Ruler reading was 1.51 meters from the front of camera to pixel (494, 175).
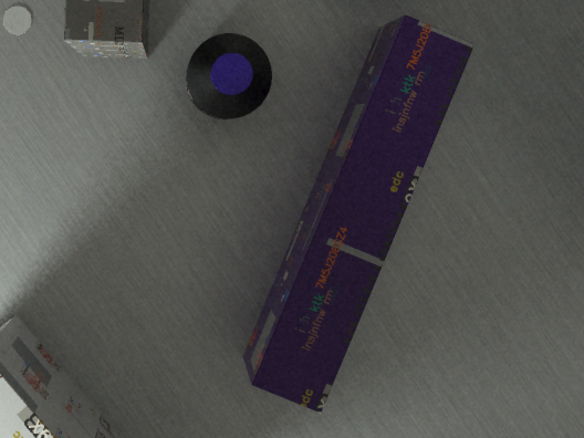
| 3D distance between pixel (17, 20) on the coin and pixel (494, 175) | 0.38 meters. |
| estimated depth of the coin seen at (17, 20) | 1.48 meters. |
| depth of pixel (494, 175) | 1.51 meters. |
